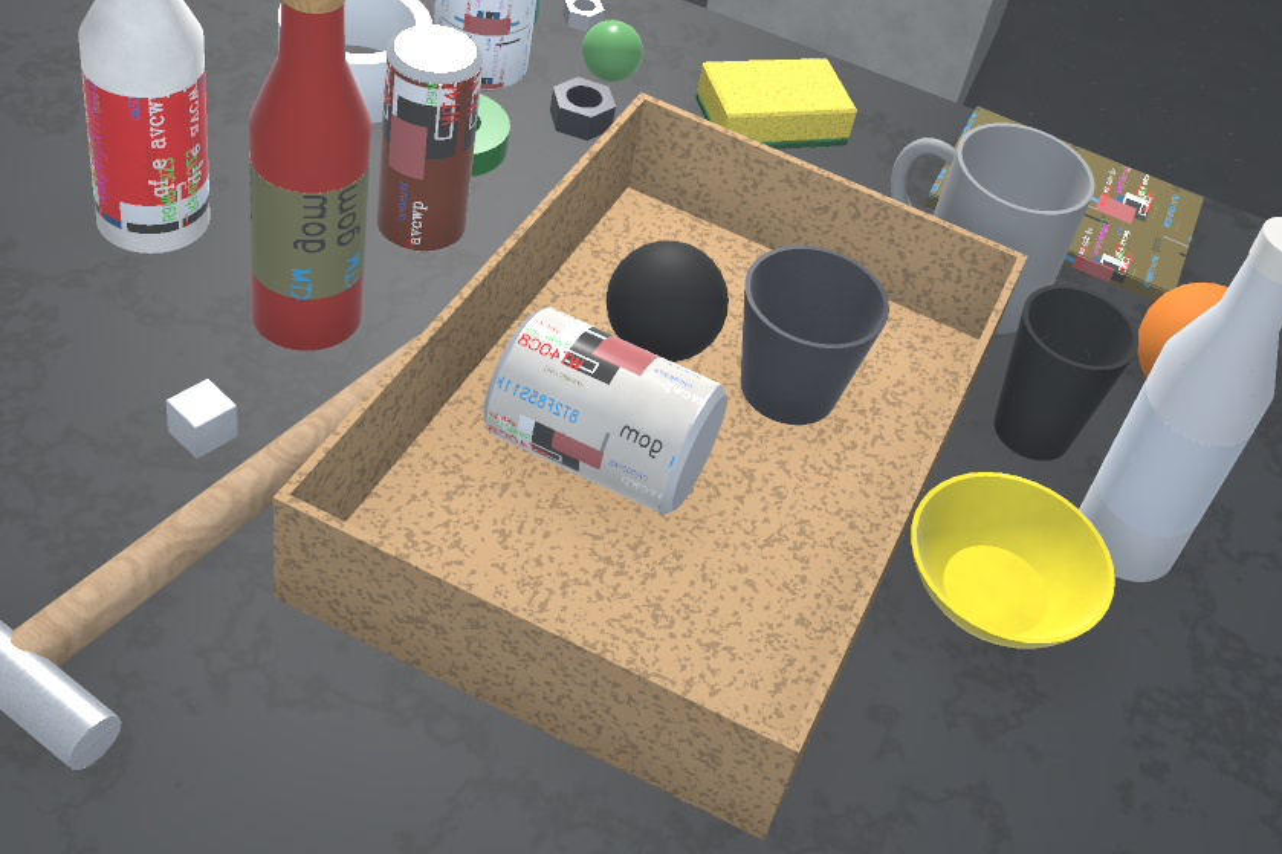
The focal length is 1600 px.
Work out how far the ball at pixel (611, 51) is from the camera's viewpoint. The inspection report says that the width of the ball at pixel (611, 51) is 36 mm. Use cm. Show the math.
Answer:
Physical size ≈ 3.6 cm (as stated)
Endpoints: (590, 29), (633, 71)
Size in pixels = sqrt((633 - 590)^2 + (71 - 29)^2) = 60 px
Depth = focal length * physical size / size in pixels = 1600 * 3.6 / 60 = 96.0 cm
